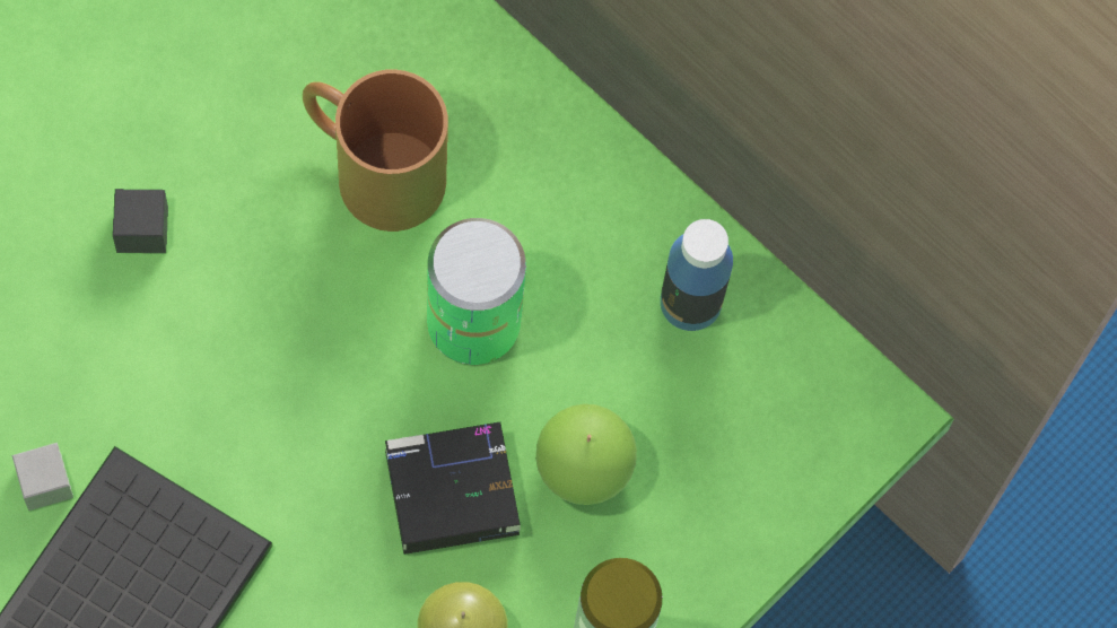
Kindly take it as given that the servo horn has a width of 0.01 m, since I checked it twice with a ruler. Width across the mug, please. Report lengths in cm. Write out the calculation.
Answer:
Depth ≈ 224.9 cm
Edges: (338, 164), (447, 119)
Span in the image = sqrt((447 - 338)^2 + (164 - 119)^2) = 118 px
Focal length ≈ 3270 px
Actual span = depth * span in the image / focal length = 224.9 * 118 / 3270 = 8.1 cm
